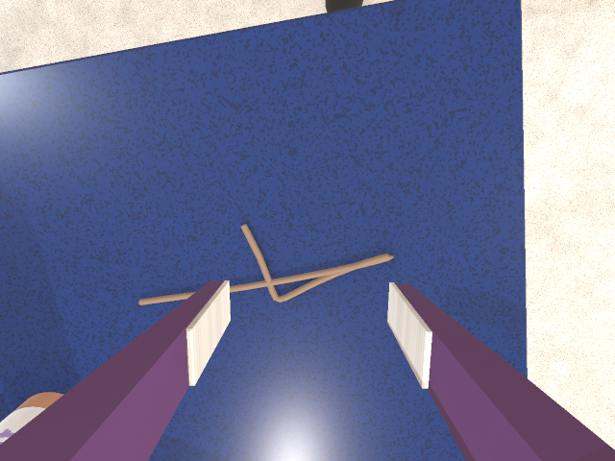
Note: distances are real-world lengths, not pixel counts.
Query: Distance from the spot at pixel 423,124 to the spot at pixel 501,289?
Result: 12.3 centimeters
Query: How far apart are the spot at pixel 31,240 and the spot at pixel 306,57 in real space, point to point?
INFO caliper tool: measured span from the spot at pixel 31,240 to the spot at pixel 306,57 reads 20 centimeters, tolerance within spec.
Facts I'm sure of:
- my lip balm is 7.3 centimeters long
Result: 20 centimeters
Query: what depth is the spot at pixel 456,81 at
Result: 18.2 centimeters
